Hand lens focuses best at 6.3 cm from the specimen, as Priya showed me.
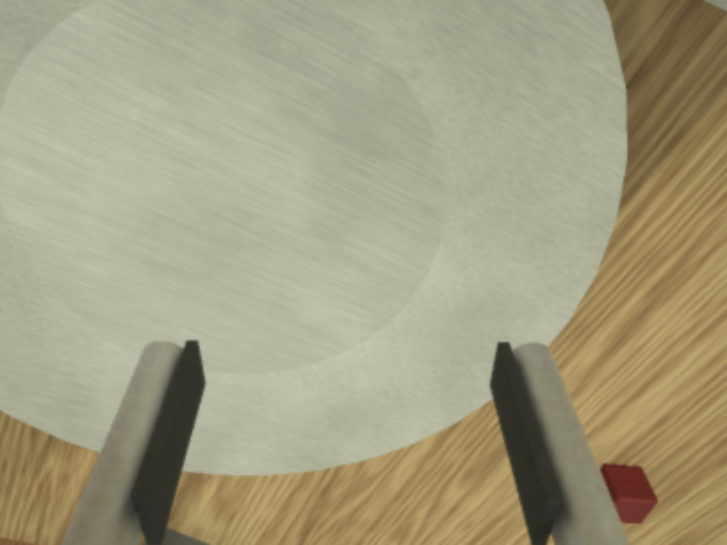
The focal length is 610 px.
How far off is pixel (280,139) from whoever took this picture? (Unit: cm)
~18.9 cm.
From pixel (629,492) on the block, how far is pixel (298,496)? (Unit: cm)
~15.9 cm.
